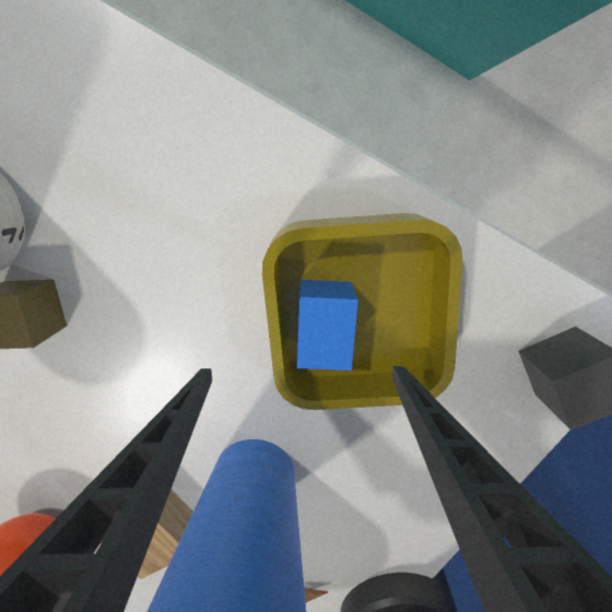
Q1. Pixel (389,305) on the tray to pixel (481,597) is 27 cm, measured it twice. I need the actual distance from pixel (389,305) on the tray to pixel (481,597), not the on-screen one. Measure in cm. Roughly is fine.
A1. 27 cm.

